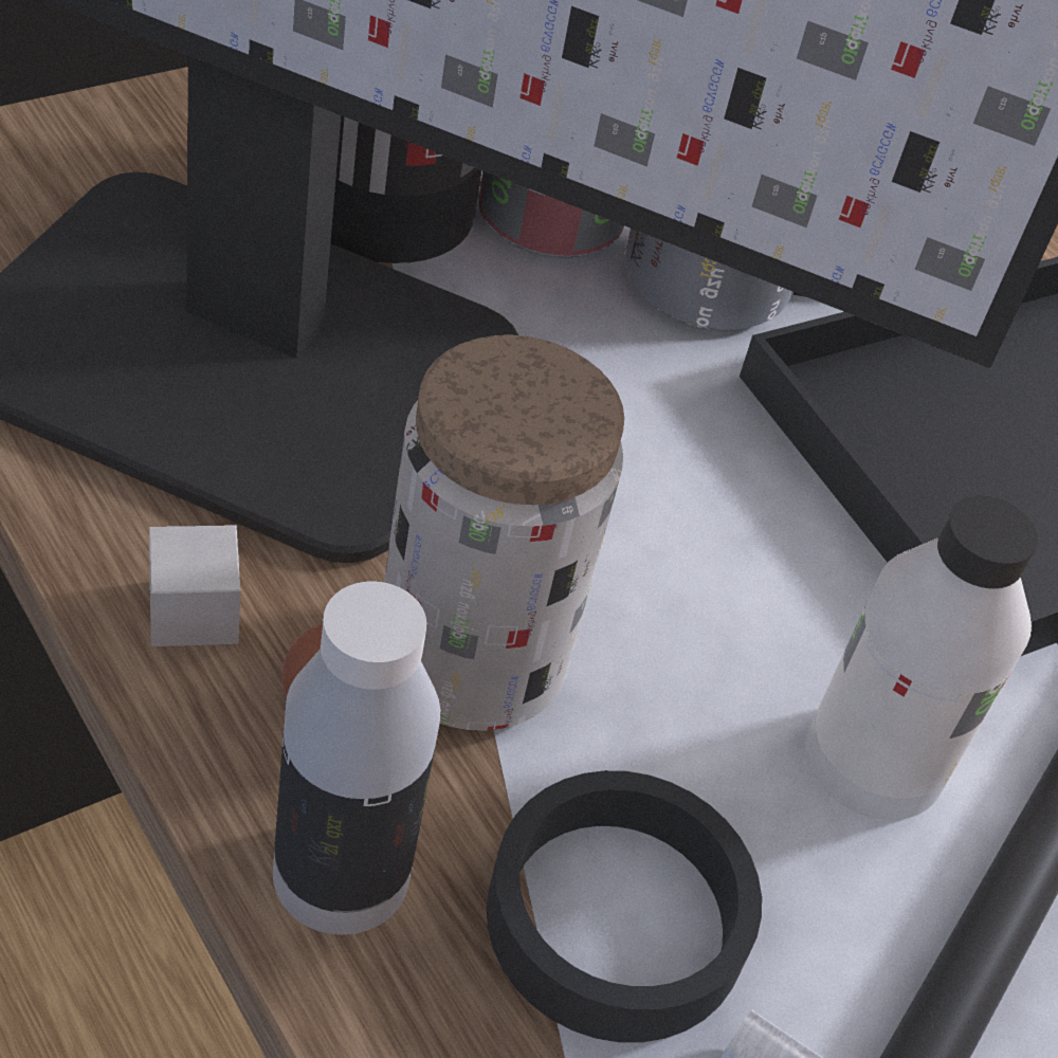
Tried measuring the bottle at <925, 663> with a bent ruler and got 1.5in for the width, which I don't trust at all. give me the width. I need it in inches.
2.1in
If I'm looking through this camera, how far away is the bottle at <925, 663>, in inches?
23.5in
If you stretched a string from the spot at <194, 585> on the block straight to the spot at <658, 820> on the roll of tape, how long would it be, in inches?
7.5in
